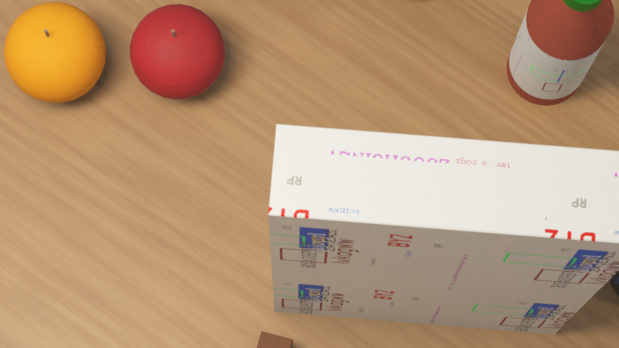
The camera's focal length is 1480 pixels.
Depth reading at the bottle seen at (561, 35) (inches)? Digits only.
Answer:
40.4
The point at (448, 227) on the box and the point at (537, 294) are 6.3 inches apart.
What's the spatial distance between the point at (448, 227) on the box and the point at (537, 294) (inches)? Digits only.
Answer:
6.3
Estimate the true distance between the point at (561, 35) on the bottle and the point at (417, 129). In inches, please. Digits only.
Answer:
5.8
